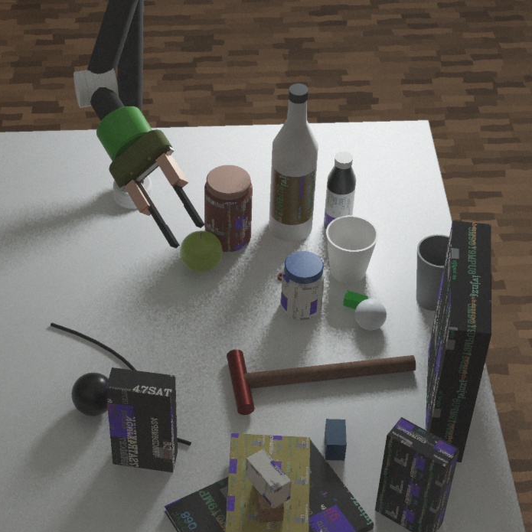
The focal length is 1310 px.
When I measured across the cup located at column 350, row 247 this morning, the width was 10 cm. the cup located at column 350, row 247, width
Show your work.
Real size ≈ 10.0 cm (given)
There's nothing to calculate: the width is 10.0 cm.
